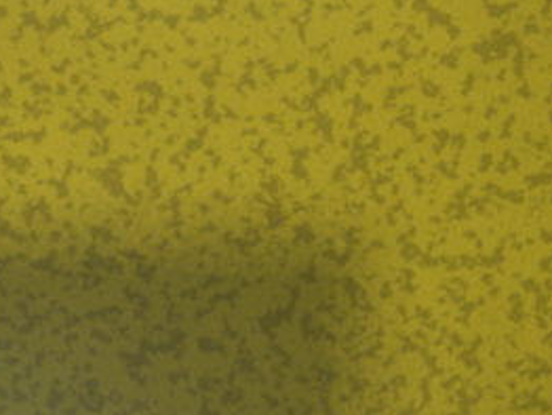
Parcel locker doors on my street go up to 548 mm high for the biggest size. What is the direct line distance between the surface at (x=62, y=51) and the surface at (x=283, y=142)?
about 34 mm
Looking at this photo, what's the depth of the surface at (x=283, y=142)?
about 149 mm
